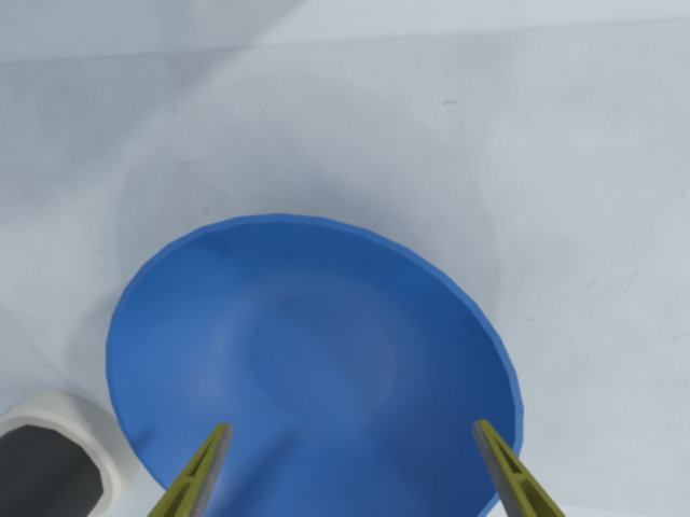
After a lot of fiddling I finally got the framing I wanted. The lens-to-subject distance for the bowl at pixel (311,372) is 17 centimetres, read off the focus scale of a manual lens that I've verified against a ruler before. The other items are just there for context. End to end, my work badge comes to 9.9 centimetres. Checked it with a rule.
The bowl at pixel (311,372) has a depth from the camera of 17 centimetres.
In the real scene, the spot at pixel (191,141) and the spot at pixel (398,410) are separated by 12.9 centimetres, point to point.
